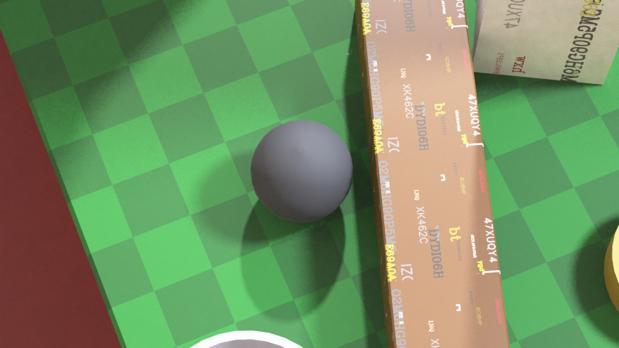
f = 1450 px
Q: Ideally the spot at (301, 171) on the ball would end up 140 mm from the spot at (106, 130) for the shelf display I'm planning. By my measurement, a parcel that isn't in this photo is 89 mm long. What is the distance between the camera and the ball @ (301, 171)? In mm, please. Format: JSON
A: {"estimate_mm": 582}
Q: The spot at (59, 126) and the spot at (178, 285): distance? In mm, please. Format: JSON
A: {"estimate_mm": 92}
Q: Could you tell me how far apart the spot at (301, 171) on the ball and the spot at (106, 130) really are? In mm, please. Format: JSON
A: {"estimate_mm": 103}
